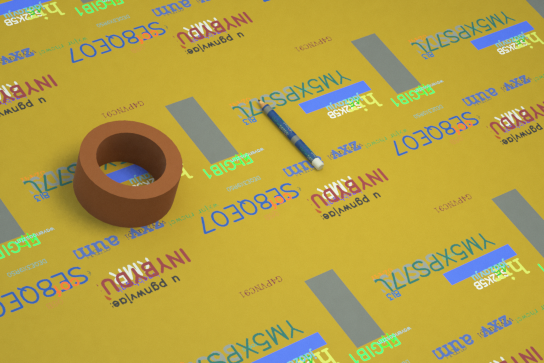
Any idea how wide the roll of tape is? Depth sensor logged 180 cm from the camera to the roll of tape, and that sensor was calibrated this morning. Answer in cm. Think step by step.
Depth ≈ 180.0 cm, as given
Opposite edges: (77, 162), (177, 185)
Span in the image = √((177 - 77)² + (185 - 162)²) = 103 px
Focal length ≈ 1640 px
True span = depth · span in the image / focal length = 180.0 · 103 / 1640 = 11.3 cm
